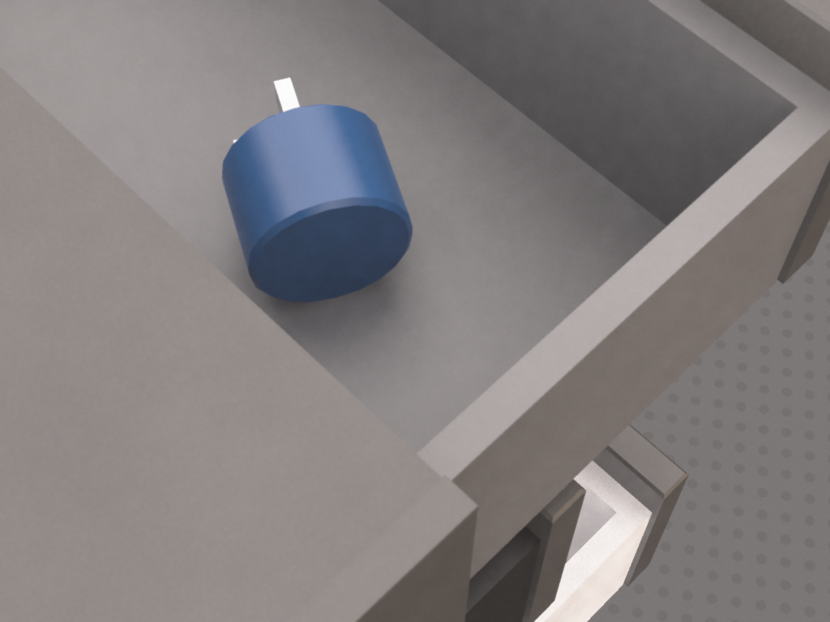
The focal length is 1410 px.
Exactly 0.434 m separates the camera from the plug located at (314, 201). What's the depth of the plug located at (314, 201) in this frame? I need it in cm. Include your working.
Distance ≈ 43.4 cm, as given
Answer: 43.4 cm
